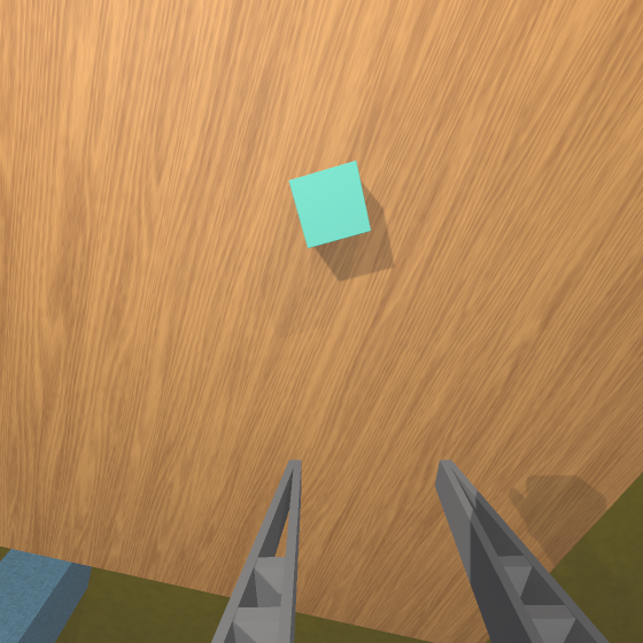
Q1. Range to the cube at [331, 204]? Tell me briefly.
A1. Close to 20.7 centimetres.

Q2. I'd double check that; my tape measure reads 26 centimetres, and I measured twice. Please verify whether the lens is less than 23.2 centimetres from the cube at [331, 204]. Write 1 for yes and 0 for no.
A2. 0

